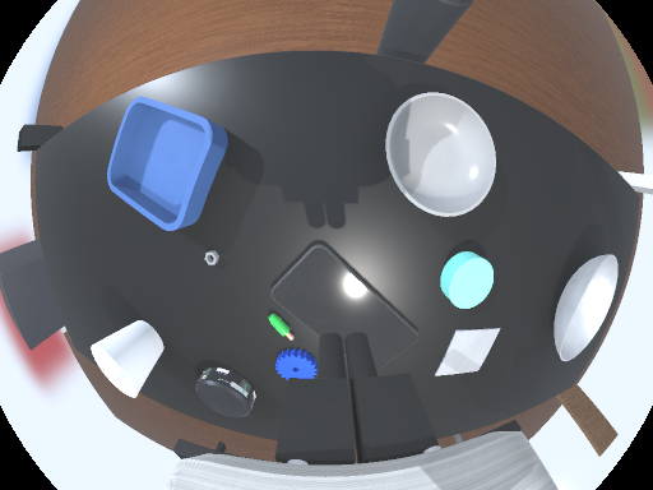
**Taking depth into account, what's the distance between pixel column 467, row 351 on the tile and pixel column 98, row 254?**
approx 55.9 centimeters

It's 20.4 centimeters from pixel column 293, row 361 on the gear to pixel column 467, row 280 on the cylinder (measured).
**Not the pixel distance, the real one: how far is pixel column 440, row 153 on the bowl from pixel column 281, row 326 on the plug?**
23 centimeters

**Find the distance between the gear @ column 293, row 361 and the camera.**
The camera is 23.3 centimeters from the gear @ column 293, row 361.

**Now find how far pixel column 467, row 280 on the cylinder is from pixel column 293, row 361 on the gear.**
That's given as 20.4 centimeters.

